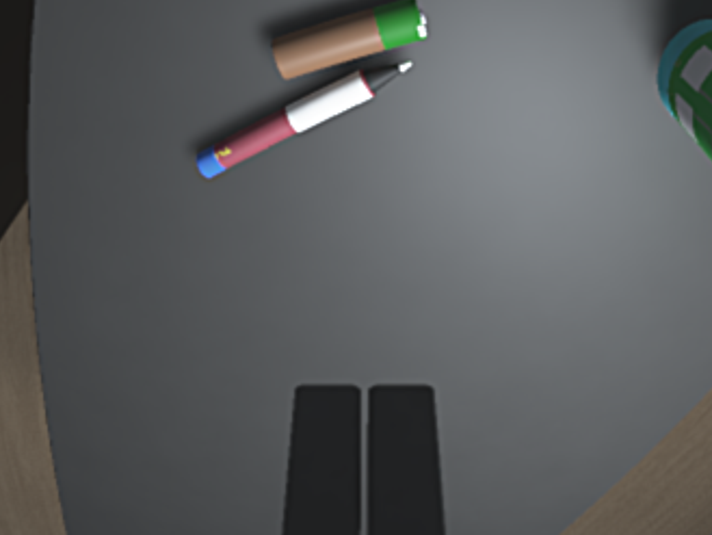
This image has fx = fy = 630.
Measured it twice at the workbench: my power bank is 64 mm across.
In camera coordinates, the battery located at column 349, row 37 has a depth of 273 mm.
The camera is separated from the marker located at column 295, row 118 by 306 mm.
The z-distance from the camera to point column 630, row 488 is 2164 mm.
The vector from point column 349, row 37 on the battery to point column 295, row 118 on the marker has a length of 52 mm.
